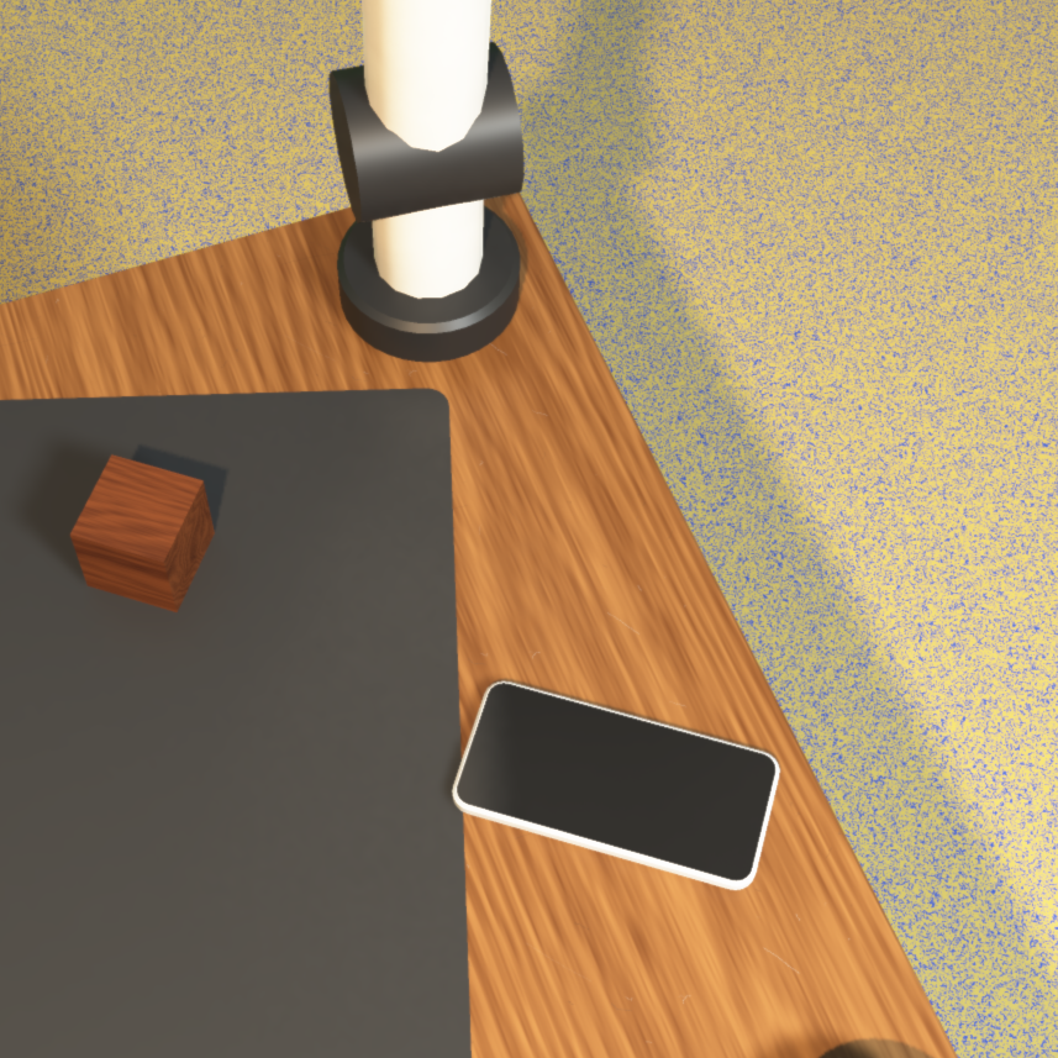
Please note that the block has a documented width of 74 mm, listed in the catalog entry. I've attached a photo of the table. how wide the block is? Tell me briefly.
74 mm wide.
